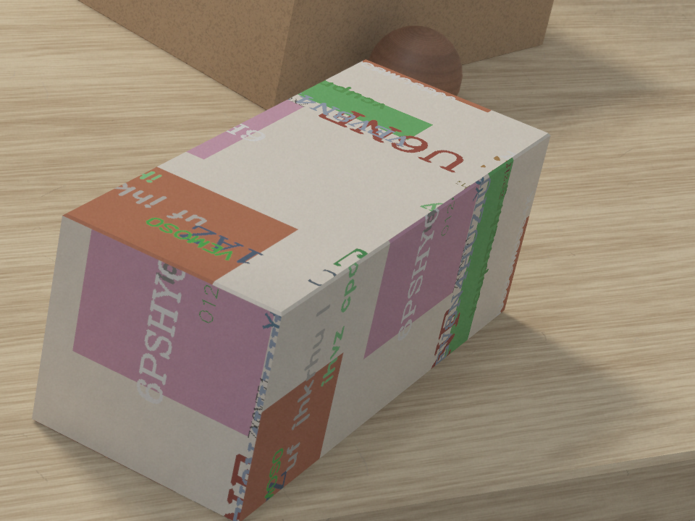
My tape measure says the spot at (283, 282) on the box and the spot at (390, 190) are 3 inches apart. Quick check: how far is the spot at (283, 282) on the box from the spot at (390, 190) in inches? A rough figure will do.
3 inches

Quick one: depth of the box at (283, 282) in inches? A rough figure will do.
~23 inches

